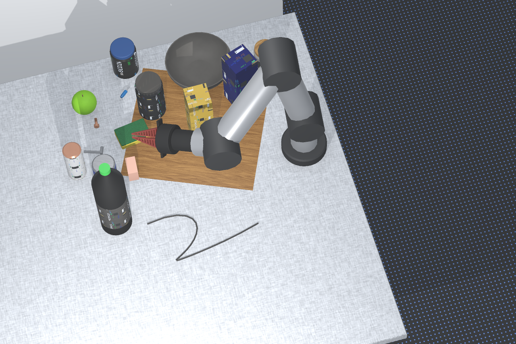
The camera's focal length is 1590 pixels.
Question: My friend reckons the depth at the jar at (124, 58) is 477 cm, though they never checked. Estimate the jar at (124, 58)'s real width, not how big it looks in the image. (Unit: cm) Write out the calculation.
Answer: Depth ≈ 459.6 cm
Edges: (111, 60), (136, 56)
Apparent size = √((136 − 111)² + (60 − 56)²) = 25 px
Physical size = depth × apparent size ÷ focal length = 459.6 × 25 ÷ 1590 = 7.2 cm
